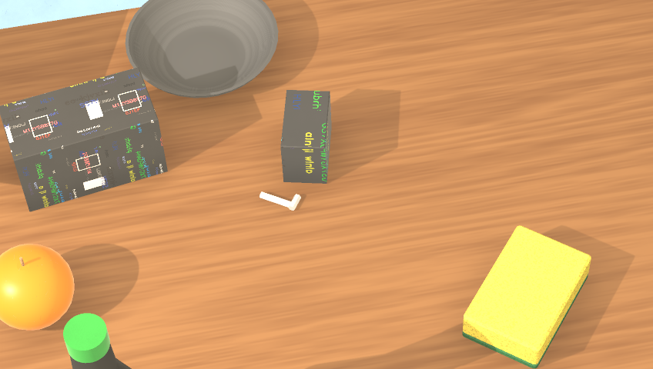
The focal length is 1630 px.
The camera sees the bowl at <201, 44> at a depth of 1.57 metres.
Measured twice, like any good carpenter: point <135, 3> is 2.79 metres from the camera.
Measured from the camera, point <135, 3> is 2.79 metres away.
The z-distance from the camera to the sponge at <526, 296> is 1.36 metres.
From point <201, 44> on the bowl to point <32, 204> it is 0.24 metres.
